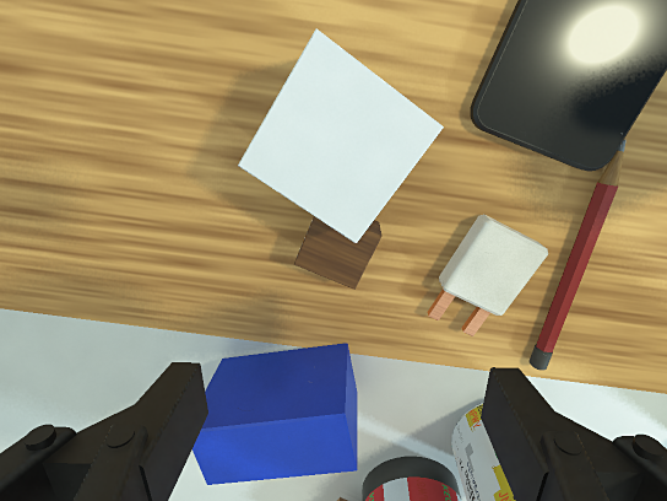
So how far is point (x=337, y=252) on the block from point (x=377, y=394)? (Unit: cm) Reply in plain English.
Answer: Straight line: 11 cm.
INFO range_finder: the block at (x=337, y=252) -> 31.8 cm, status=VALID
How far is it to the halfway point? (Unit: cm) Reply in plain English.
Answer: Going by the figure you gave, it's 15.9 cm.
